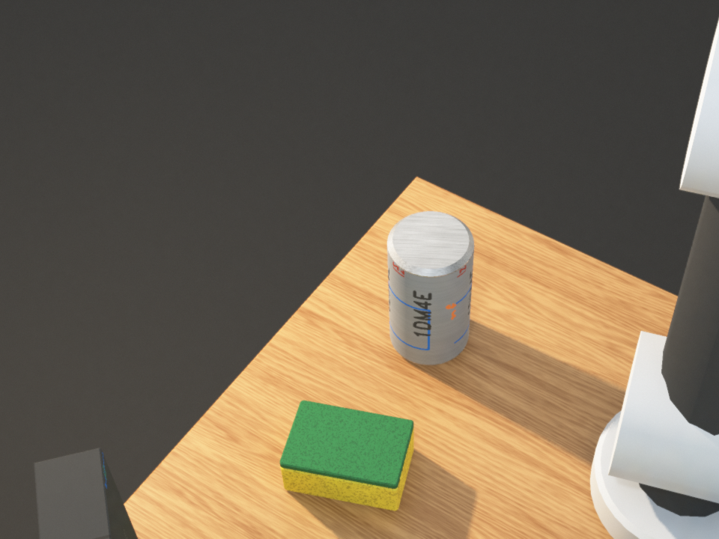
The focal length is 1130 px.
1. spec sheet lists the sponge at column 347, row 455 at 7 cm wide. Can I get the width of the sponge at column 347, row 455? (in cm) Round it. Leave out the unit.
7
